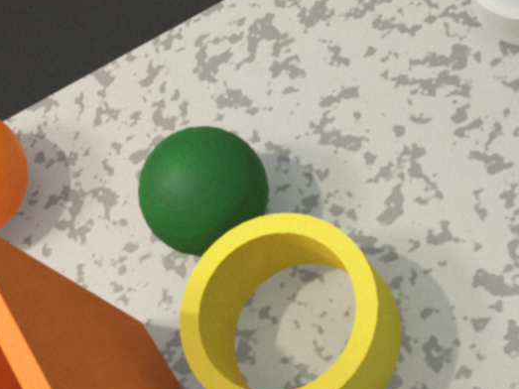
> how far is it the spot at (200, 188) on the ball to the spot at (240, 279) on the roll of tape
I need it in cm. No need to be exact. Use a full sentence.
A string stretched from the spot at (200, 188) on the ball to the spot at (240, 279) on the roll of tape would measure 5 centimetres.
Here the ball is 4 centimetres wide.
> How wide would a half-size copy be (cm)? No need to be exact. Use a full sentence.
It works out to 2 centimetres.
